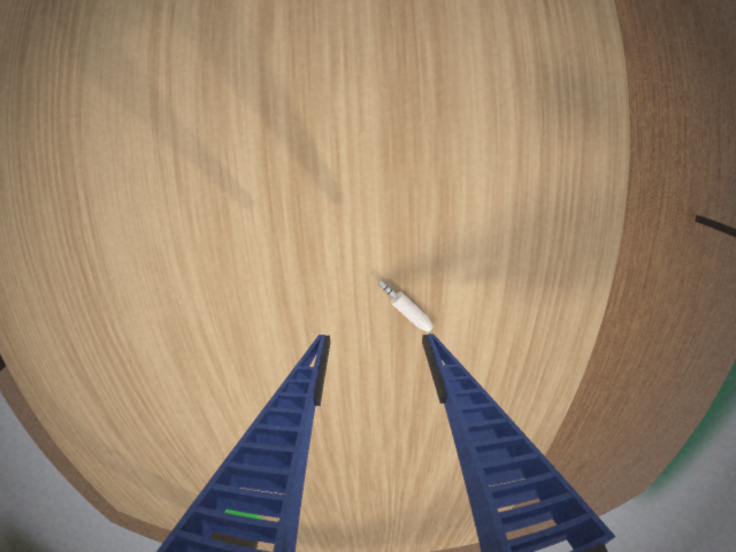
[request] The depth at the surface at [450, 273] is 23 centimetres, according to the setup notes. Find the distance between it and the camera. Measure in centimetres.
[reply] It's 23 centimetres away.
